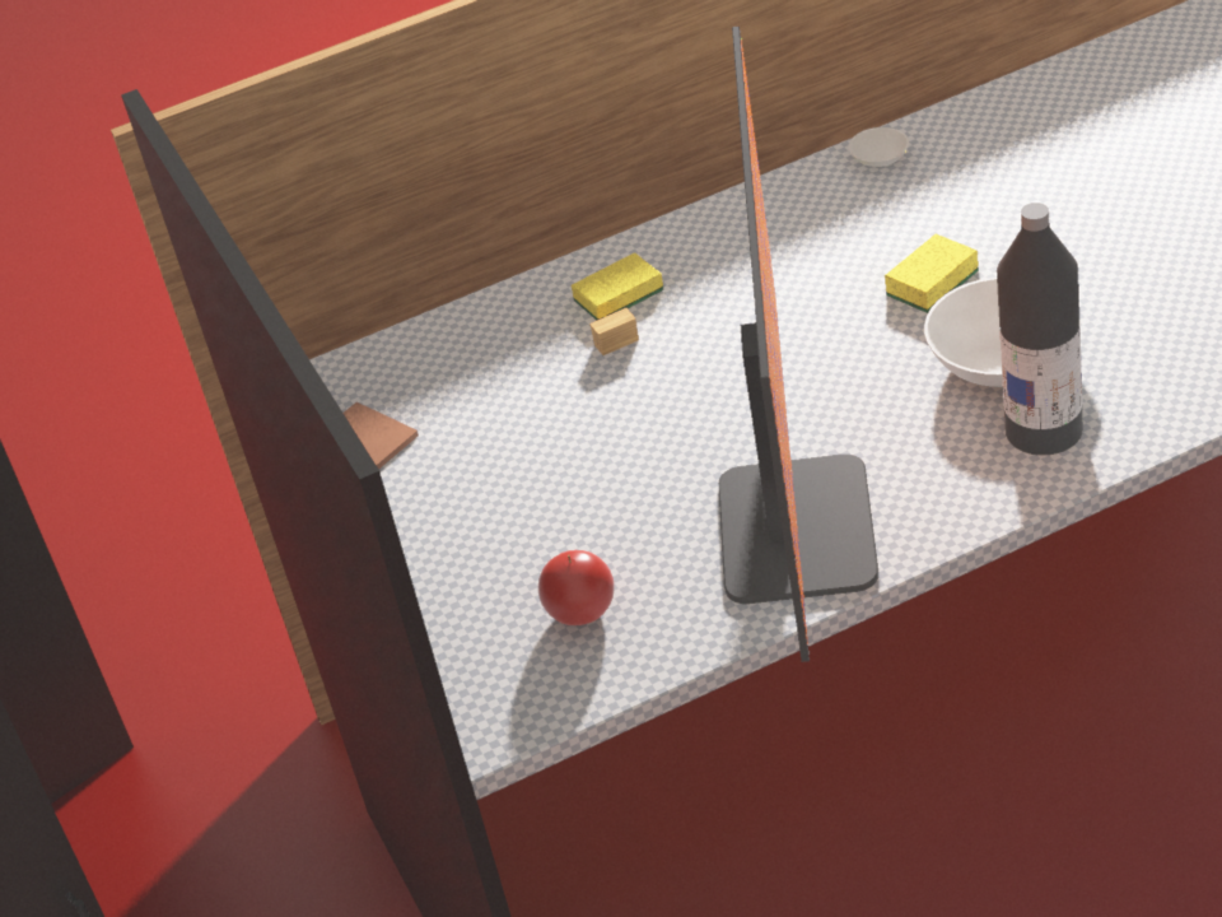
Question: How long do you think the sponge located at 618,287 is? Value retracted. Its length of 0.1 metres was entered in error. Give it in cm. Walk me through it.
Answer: Distance from the camera ≈ 297.6 cm
Edges: (581, 305), (654, 269)
Size in the image = √((654 - 581)² + (305 - 269)²) = 81 px
Focal length ≈ 2340 px
Real size = distance from the camera · size in the image / focal length = 297.6 · 81 / 2340 = 10.3 cm
